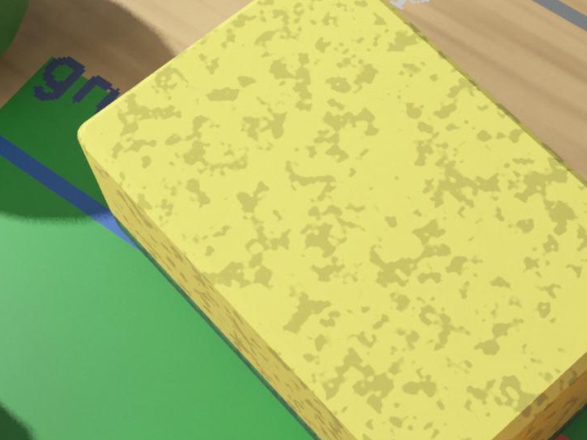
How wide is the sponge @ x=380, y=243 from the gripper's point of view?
73 mm
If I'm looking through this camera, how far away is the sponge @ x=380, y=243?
240 mm
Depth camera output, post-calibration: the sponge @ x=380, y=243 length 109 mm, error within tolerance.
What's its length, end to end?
109 mm
